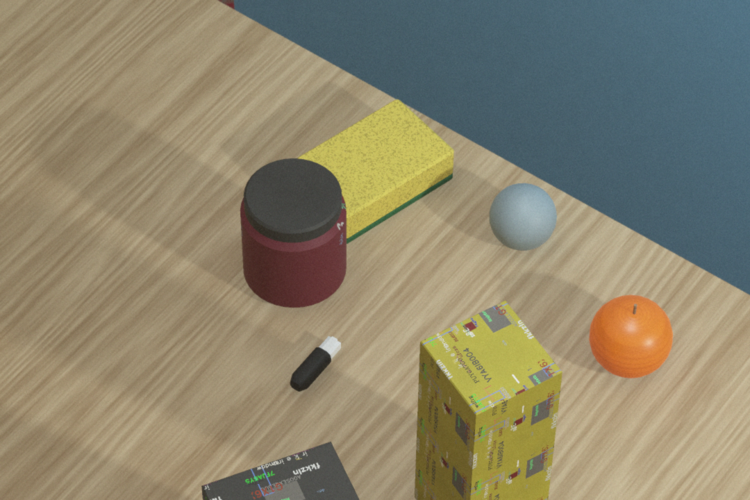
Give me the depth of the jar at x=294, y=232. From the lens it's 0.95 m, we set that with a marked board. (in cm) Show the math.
Depth = 95.0 cm (as stated)
So the depth is 95.0 cm.
